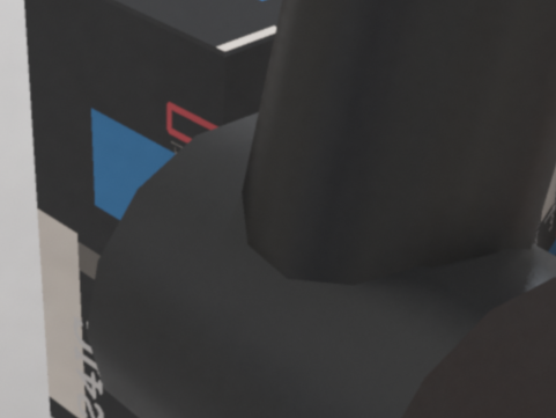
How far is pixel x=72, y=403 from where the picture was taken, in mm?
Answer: 412 mm
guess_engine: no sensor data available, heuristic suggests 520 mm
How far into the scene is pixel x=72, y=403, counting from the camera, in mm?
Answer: 412 mm
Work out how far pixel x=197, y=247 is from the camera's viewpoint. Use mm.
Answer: 242 mm
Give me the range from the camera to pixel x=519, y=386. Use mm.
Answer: 229 mm
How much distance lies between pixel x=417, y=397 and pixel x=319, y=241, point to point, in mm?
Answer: 30 mm
